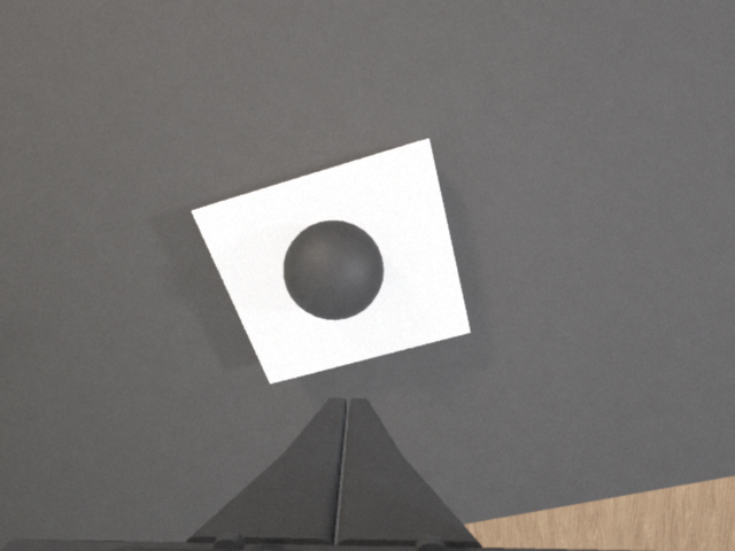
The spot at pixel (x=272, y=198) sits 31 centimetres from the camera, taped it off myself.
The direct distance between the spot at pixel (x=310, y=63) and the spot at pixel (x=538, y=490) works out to 64 centimetres.
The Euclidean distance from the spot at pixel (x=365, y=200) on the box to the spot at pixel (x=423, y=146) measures 7 centimetres.
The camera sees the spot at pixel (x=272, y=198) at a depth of 31 centimetres.
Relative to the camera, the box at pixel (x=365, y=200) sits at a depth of 31 centimetres.
